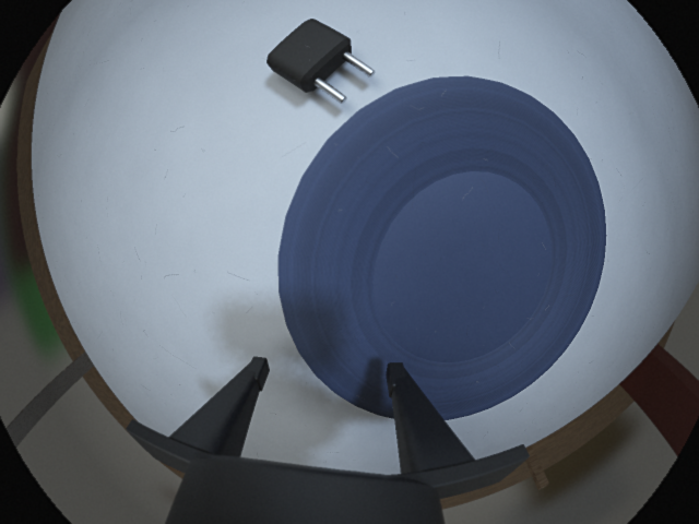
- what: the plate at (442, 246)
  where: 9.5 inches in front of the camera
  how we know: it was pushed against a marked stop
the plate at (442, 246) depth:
9.5 inches
